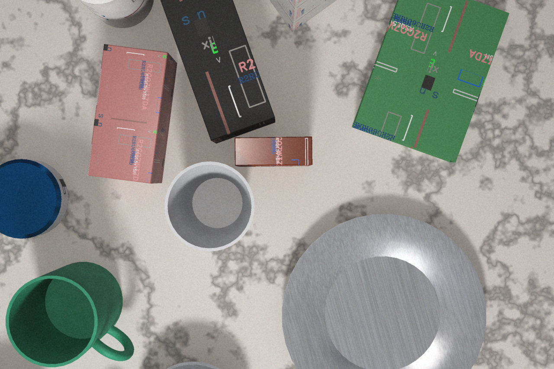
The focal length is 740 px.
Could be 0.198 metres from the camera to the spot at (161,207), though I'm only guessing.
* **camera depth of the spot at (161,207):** 0.818 metres
